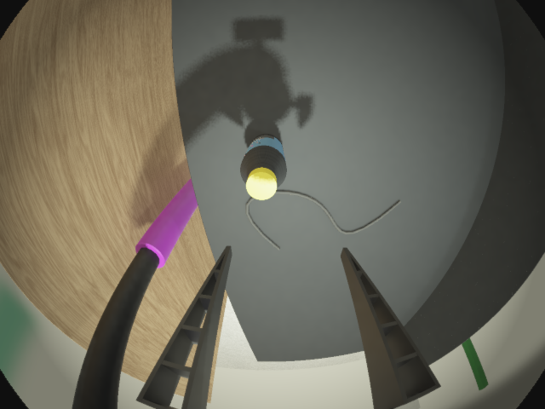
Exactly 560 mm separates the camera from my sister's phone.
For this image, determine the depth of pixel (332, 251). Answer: roughly 431 mm
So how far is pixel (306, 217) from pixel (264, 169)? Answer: roughly 213 mm
